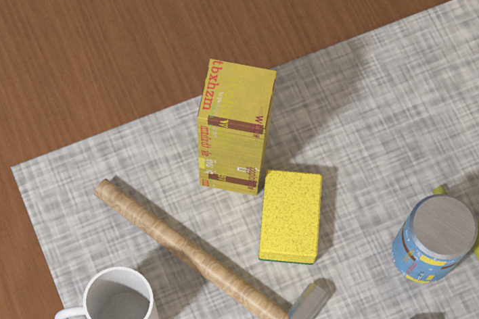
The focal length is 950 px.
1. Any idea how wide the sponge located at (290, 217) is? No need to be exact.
7 centimetres wide.
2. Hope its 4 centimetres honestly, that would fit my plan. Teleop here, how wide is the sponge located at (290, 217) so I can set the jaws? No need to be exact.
I'd say 7 centimetres.
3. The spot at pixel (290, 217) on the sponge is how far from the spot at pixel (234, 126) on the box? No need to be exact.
Just about 17 centimetres.
